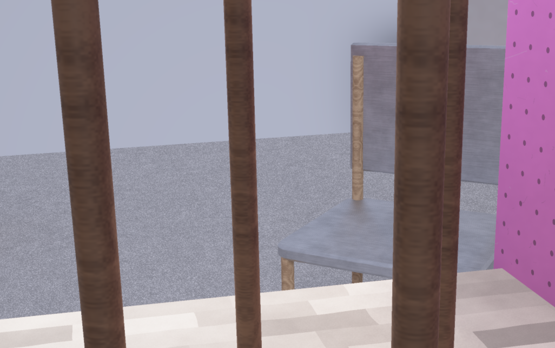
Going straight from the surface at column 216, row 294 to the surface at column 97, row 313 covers 2.455m.
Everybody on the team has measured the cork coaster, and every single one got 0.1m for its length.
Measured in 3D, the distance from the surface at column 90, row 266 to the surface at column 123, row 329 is 0.018m.
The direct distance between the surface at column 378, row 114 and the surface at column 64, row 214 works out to 1.993m.
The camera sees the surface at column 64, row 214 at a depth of 3.495m.
